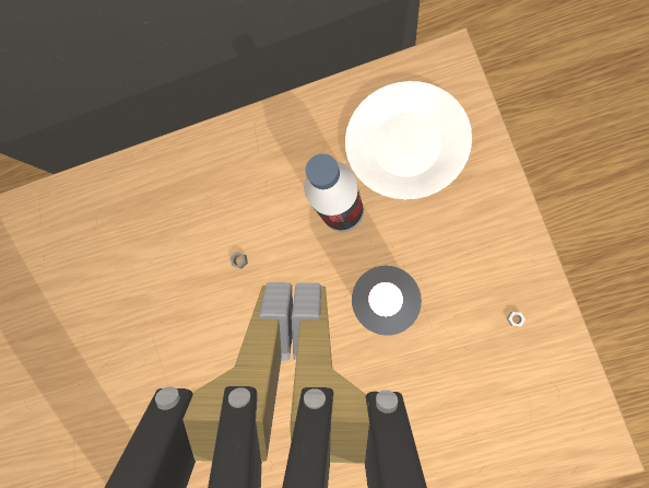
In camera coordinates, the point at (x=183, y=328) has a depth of 53cm.
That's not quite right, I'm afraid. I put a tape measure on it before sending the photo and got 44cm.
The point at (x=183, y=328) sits 44cm from the camera.
